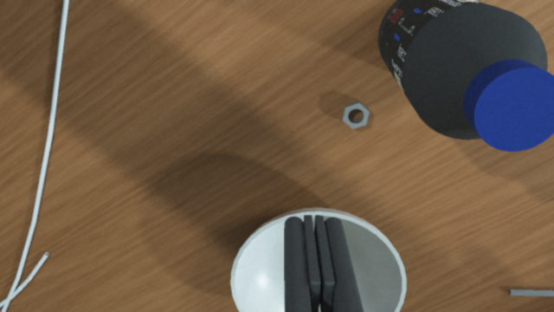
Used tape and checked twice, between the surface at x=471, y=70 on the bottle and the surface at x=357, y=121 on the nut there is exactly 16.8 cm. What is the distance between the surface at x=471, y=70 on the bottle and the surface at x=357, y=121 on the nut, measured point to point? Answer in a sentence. A string stretched from the surface at x=471, y=70 on the bottle to the surface at x=357, y=121 on the nut would measure 16.8 cm.
